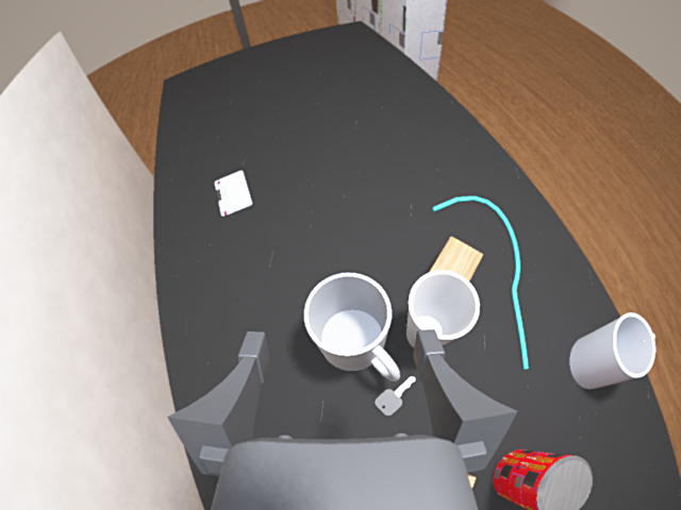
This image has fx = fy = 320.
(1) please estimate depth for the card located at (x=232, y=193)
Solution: Approximately 52.6 centimeters
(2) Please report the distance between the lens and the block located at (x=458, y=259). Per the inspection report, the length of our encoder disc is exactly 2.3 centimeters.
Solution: Approximately 37.4 centimeters
